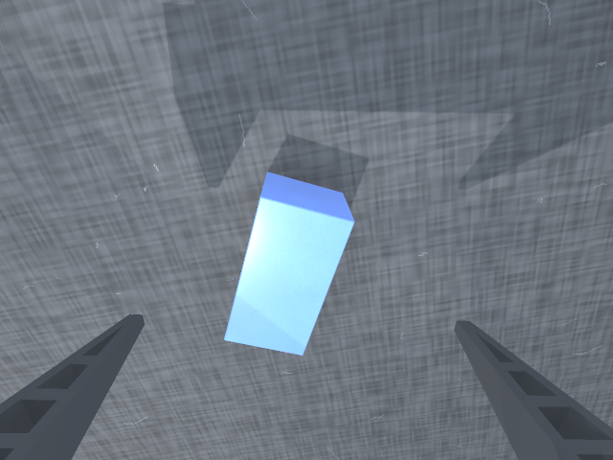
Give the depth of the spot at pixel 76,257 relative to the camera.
163 millimeters
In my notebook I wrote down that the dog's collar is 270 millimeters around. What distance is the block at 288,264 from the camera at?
129 millimeters
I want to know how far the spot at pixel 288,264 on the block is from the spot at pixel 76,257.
112 millimeters
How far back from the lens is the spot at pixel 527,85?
137 millimeters
